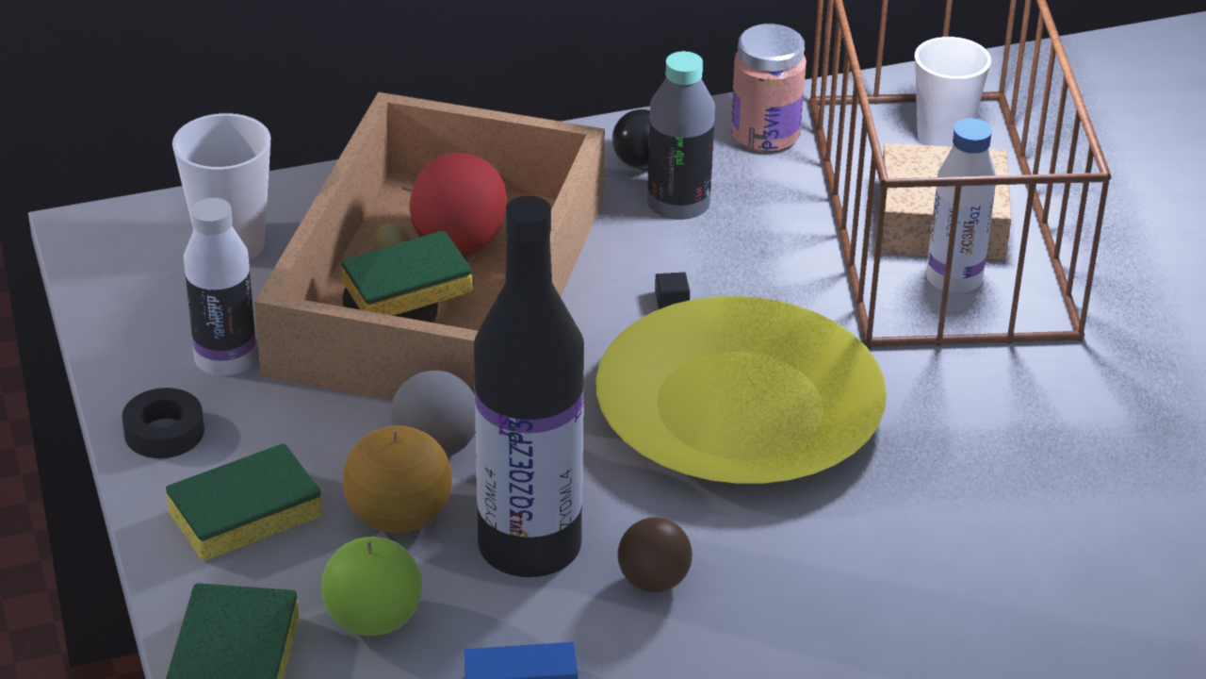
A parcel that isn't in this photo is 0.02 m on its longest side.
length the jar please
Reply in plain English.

The true length of the jar, not its pixel size, is 0.11 m.

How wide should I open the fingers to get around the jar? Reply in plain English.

The span of the jar from edge to edge is 0.06 m.

